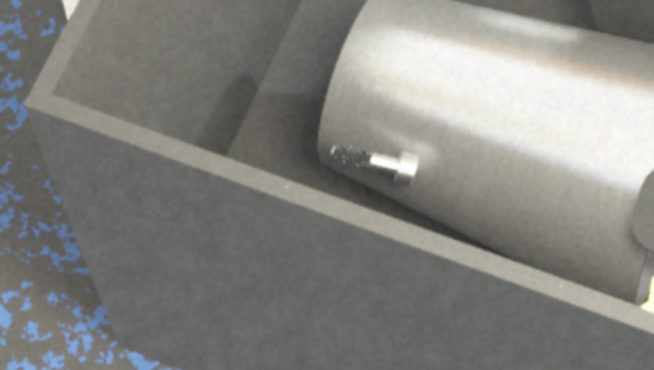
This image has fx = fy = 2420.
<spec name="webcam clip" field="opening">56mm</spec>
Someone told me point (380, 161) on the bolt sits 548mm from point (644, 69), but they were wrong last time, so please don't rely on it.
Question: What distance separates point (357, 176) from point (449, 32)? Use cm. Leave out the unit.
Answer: 5.4

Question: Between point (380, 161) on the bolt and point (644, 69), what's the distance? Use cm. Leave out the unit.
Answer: 8.2

